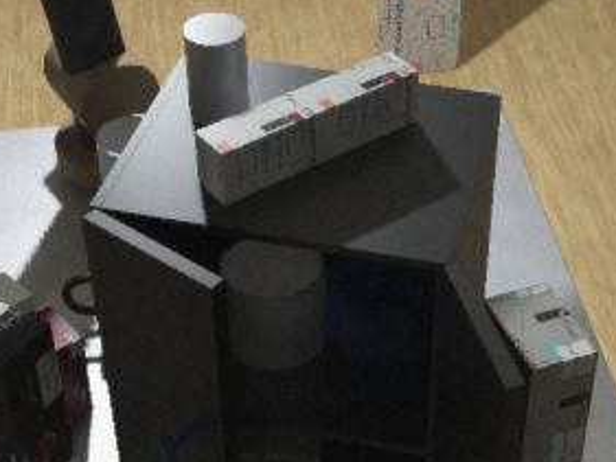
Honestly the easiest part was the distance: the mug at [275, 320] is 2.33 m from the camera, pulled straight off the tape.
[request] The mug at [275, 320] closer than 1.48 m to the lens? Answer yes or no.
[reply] no
